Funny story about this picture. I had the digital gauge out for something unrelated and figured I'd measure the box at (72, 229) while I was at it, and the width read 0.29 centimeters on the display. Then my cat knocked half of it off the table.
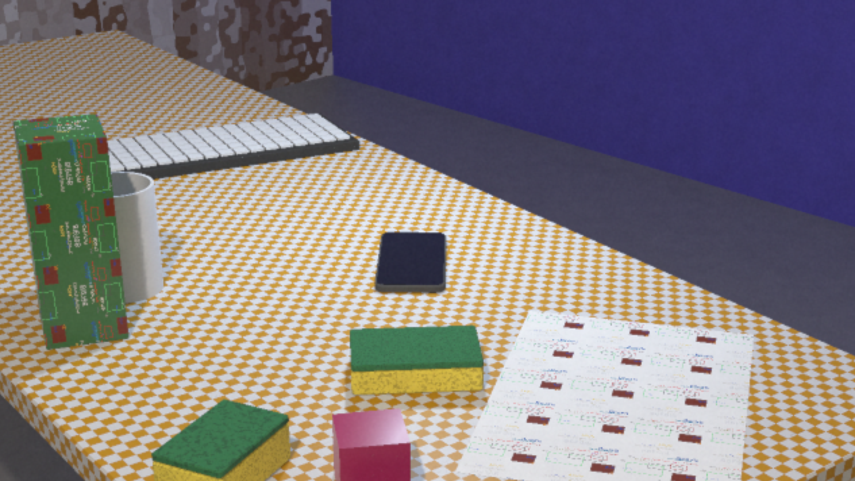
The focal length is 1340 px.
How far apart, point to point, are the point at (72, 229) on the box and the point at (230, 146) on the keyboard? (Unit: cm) 52.7 centimeters
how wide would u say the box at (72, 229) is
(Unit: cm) 0.29 centimeters can't be right. It looks like about 7 centimeters.
